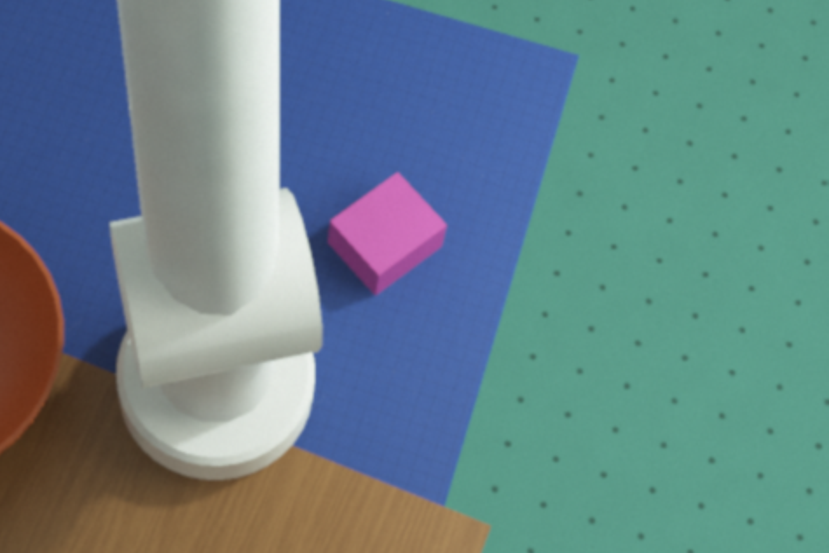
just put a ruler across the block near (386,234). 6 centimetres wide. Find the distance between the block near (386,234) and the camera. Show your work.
Actual span = 6.0 cm (given)
Edge pixels: (347, 262), (424, 204)
Span in pixels = √((424 − 347)² + (262 − 204)²) = 96 px
Focal length ≈ 1890 px
Depth = focal length × actual span ÷ span in pixels = 1890 × 6.0 ÷ 96 = 118.1 cm
